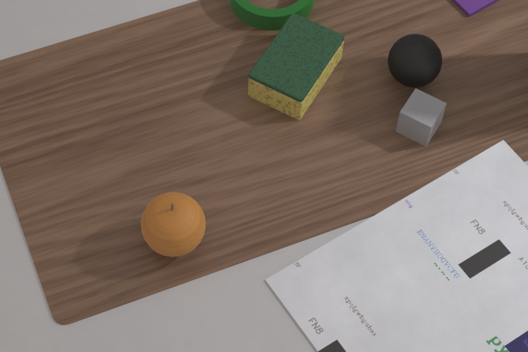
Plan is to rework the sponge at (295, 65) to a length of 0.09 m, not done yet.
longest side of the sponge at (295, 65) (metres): 0.1
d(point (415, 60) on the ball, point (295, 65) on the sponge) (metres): 0.12
